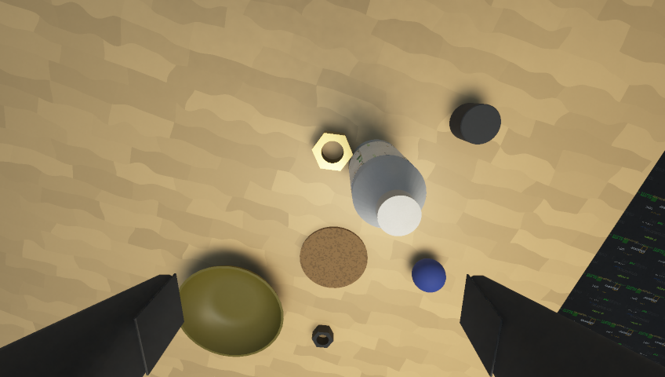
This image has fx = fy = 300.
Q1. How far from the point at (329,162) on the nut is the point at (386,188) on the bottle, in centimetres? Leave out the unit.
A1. 12.1

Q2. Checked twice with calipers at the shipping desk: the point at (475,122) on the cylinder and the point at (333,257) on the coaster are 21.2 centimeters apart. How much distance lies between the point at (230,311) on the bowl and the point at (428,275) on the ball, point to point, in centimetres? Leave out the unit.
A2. 25.3

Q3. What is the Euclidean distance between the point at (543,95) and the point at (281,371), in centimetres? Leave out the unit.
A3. 46.8

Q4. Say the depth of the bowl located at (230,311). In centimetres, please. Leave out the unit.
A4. 39.1

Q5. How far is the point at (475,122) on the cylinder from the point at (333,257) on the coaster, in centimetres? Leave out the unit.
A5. 21.2

